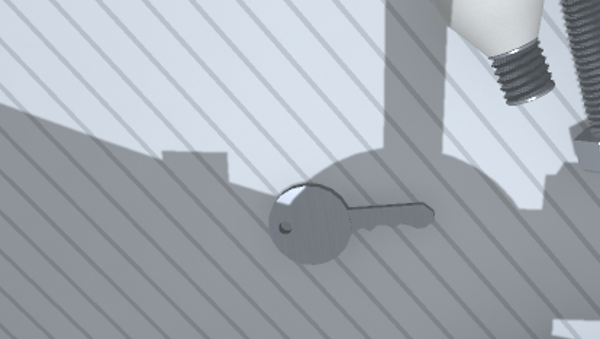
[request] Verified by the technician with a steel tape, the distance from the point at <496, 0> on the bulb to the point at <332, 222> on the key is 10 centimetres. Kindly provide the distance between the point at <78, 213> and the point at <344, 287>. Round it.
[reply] 10 centimetres
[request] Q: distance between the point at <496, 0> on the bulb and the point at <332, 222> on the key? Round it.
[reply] 10 centimetres
